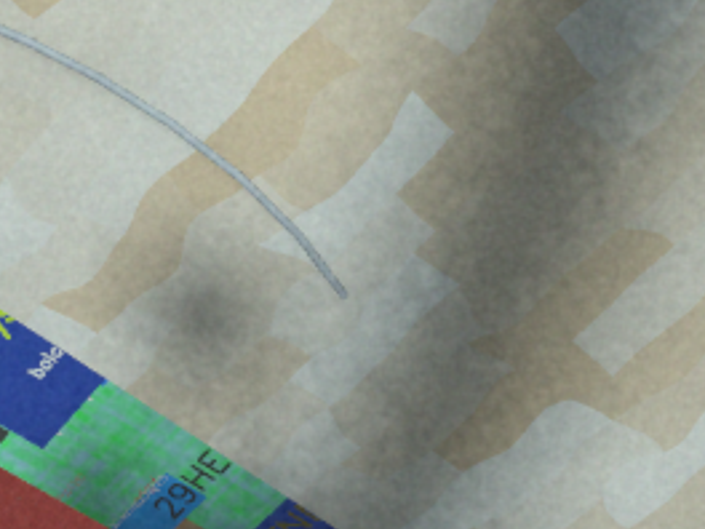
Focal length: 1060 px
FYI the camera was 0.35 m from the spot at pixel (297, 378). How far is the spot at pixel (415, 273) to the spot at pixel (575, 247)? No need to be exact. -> 0.05 m
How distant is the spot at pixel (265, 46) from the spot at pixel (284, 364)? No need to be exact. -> 0.11 m
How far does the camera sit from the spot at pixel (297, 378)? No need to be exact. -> 0.35 m
